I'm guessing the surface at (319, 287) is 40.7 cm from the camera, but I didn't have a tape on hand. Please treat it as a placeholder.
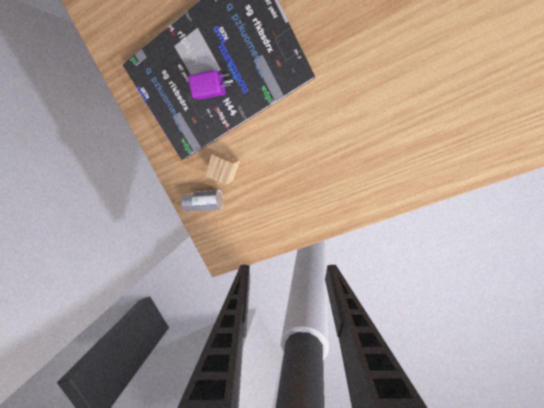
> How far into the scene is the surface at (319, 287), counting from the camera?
62.8 cm
